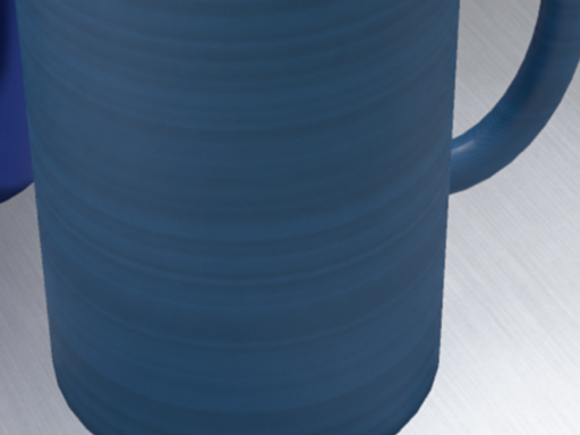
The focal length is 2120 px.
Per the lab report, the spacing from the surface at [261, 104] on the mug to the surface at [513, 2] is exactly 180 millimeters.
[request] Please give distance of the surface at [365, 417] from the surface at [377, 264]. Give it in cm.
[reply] approx. 3.5 cm
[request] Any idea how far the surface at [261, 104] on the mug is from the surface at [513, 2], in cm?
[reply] 18 cm
